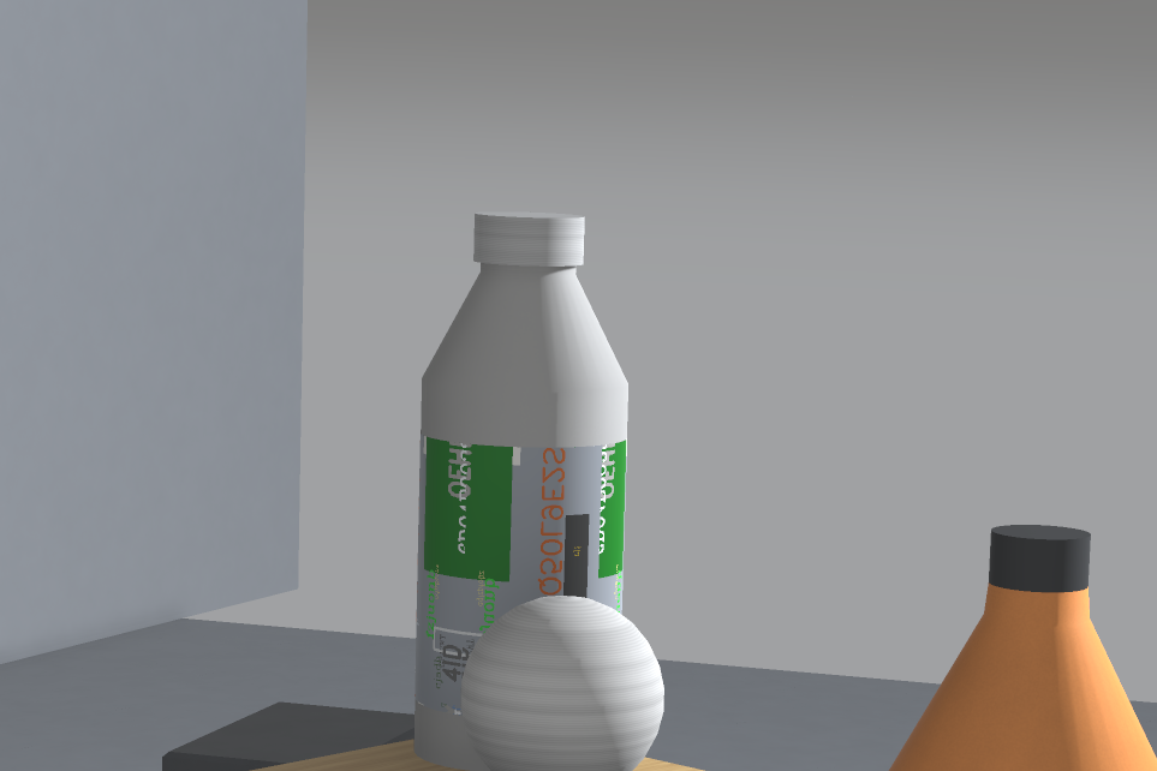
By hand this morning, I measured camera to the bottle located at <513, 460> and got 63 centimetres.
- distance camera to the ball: 60 centimetres.
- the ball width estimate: 4 centimetres.
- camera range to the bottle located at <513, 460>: 63 centimetres.
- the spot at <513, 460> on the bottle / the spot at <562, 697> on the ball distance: 6 centimetres.
